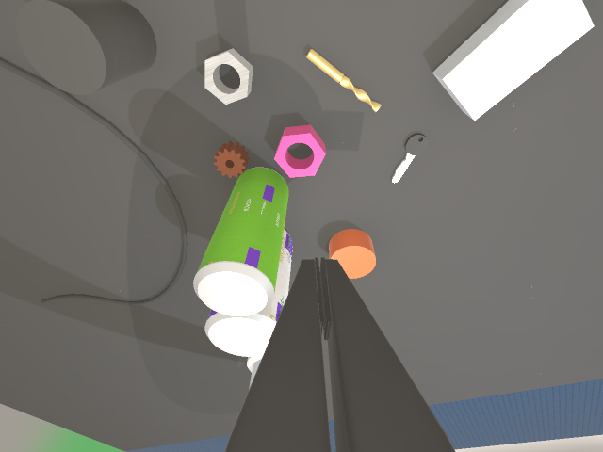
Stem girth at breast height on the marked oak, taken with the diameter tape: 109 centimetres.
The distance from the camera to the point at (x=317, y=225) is 32 centimetres.
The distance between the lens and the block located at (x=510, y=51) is 19 centimetres.
